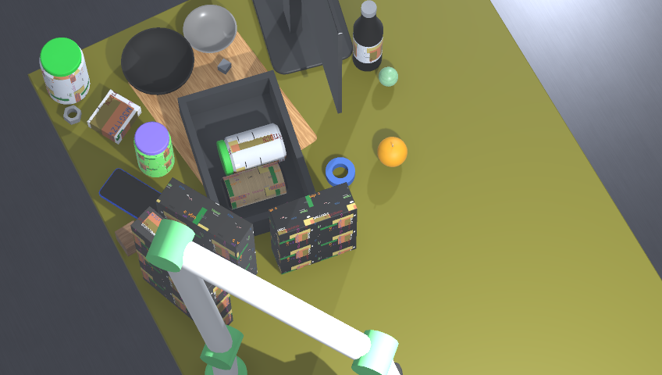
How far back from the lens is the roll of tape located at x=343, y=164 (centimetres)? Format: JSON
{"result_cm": 437}
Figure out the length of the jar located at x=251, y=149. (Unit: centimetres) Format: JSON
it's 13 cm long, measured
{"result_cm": 13}
